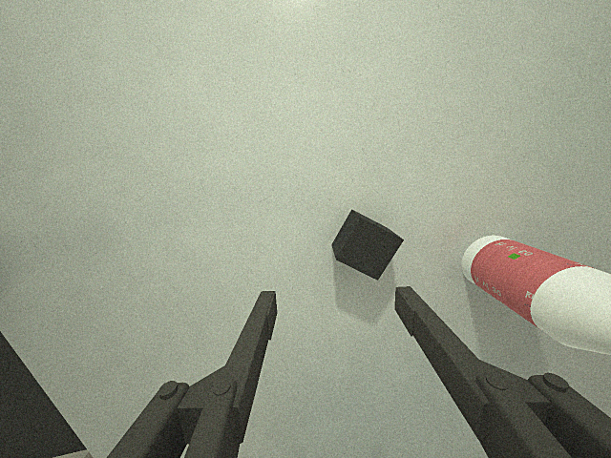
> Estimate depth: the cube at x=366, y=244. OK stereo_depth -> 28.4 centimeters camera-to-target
28.4 centimeters
